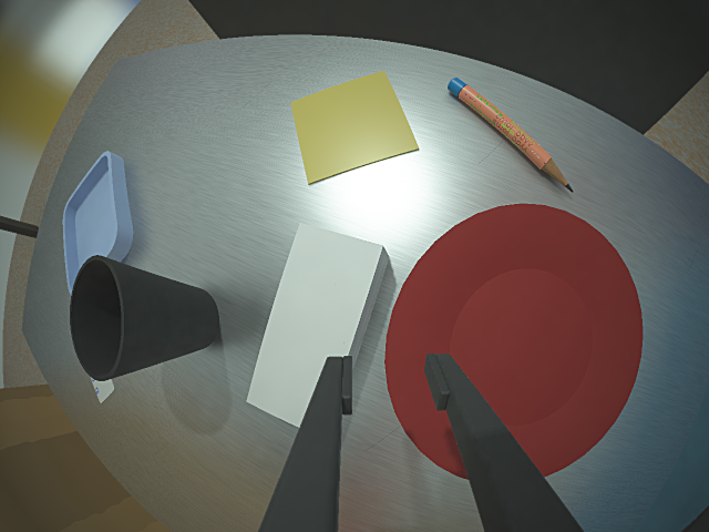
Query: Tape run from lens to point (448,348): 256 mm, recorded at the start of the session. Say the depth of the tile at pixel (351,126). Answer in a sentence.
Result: Relative to the camera, the tile at pixel (351,126) sits at a depth of 309 mm.
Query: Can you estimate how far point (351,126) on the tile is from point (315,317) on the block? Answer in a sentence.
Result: The Euclidean distance from point (315,317) on the block to point (351,126) on the tile measures 211 mm.
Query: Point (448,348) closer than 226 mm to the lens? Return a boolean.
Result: False
